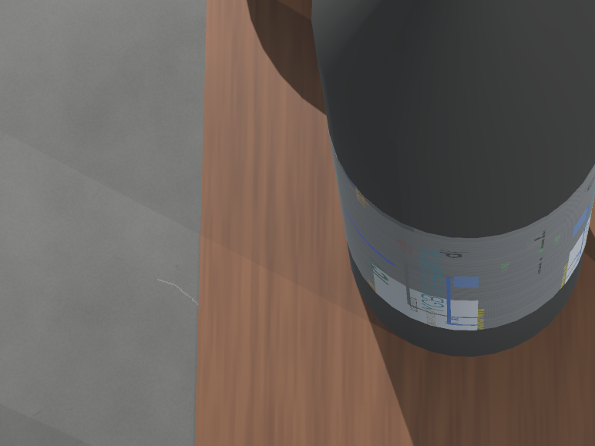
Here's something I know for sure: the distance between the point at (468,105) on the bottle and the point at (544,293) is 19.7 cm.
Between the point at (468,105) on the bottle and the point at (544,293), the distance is 19.7 cm.
